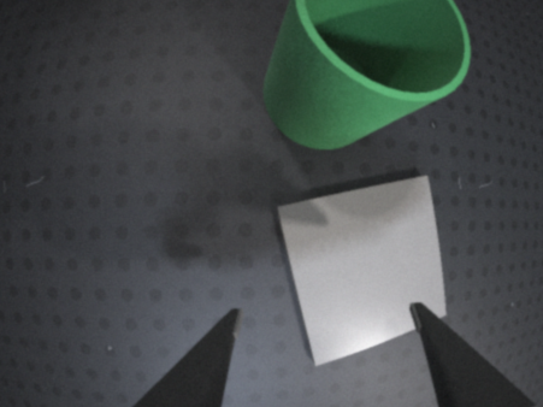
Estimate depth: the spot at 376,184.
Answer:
Roughly 184 millimetres from the viewpoint.
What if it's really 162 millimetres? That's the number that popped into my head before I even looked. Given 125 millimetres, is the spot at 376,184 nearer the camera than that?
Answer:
no
